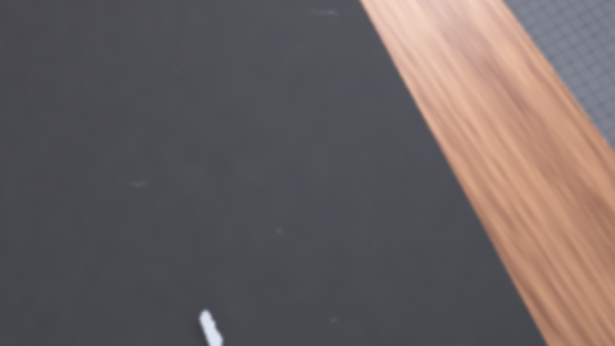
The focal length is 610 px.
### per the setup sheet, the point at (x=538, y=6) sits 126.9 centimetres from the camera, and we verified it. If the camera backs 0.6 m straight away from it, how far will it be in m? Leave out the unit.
1.869

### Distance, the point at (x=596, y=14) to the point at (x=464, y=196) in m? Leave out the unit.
1.094

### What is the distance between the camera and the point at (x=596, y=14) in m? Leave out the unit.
1.277

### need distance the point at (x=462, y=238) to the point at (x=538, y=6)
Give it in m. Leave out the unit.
1.066

